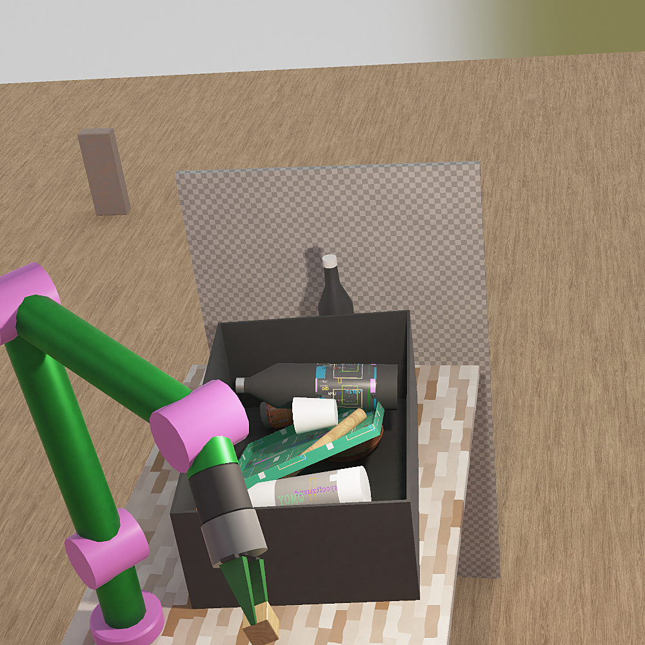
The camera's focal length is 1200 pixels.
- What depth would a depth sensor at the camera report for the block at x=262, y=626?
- 1.57 m
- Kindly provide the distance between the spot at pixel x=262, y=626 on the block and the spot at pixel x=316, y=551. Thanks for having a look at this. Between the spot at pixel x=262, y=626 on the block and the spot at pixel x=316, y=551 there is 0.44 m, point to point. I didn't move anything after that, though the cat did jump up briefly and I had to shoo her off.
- 0.44 m
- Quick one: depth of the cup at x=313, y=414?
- 2.18 m
